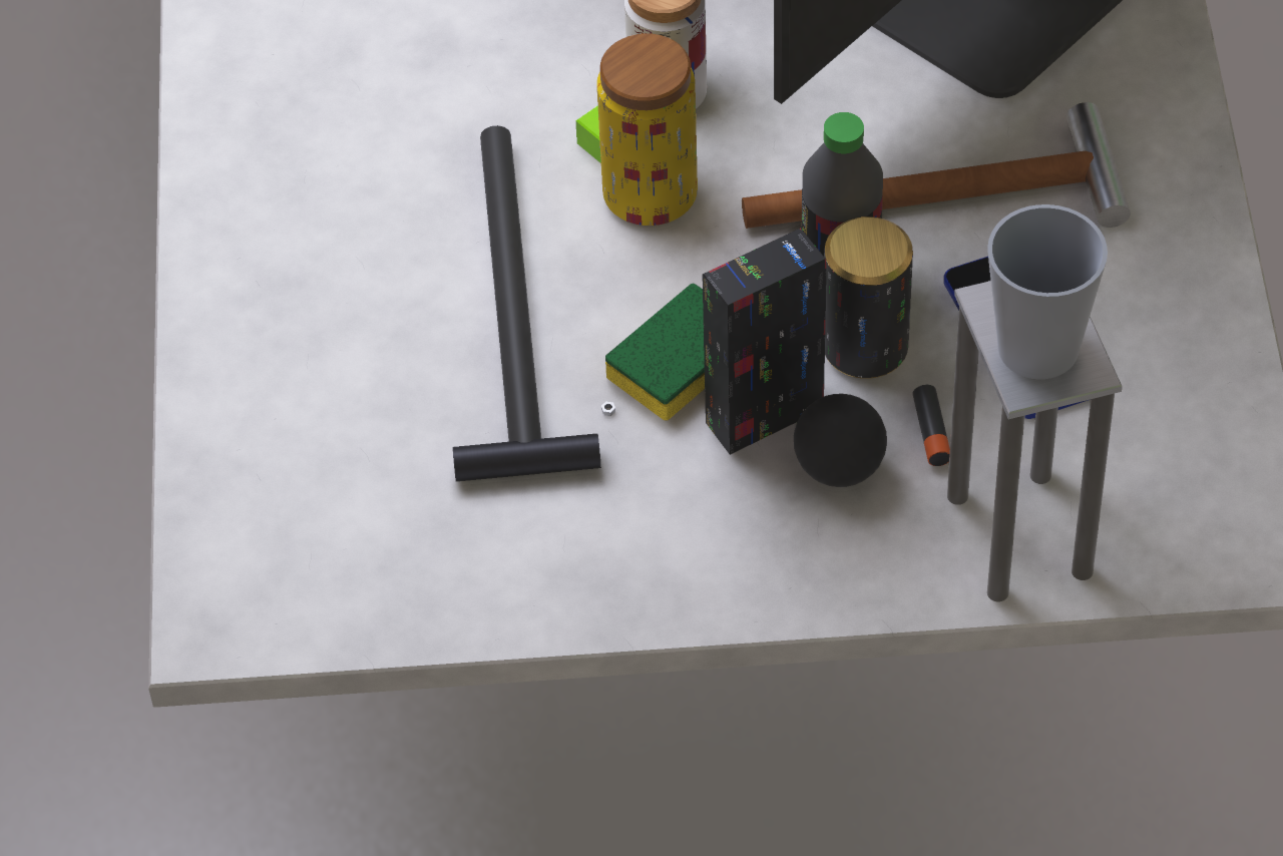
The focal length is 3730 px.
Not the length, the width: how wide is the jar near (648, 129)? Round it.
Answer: 7 centimetres
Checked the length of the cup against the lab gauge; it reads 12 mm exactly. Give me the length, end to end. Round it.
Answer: About 12 centimetres, going by the photo. Is 12 mm a typo?
